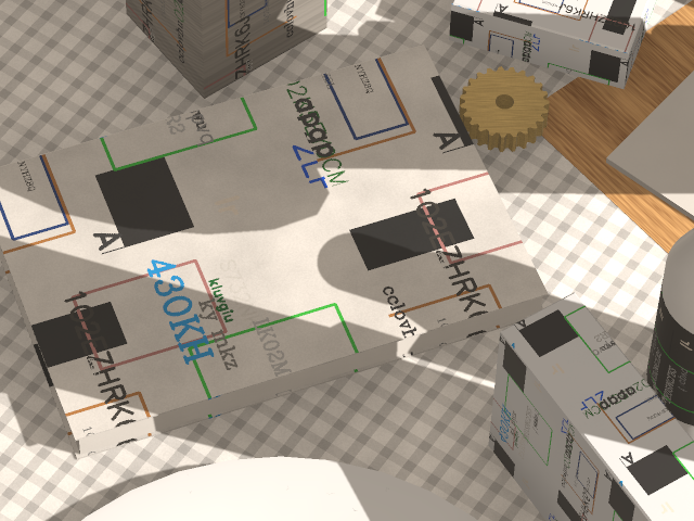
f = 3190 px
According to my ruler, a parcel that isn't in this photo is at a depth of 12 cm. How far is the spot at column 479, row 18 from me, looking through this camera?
approximately 151 cm

